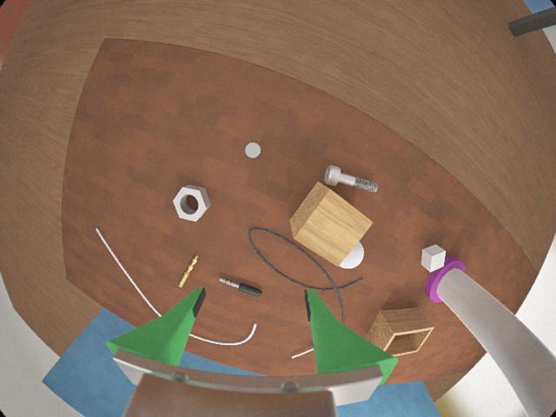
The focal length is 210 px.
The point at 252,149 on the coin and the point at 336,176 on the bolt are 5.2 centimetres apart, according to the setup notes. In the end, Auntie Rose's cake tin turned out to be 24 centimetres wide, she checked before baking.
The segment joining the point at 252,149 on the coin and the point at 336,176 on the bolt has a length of 5.2 centimetres.
